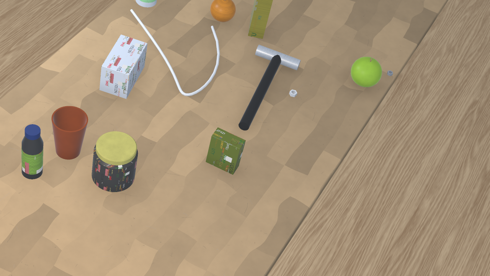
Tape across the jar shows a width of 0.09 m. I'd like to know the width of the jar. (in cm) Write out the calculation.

Actual size: about 9.0 cm (given)
Answer: 9.0 cm
